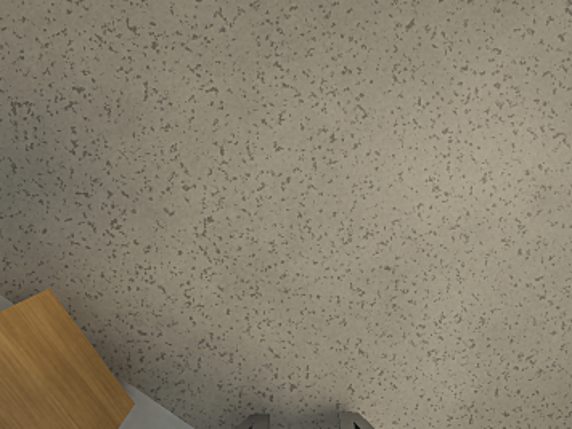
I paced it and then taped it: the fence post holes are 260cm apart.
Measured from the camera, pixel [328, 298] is 9.8cm away.
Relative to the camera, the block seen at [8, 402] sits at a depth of 8.2cm.
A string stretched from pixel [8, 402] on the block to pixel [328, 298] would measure 7.2cm.
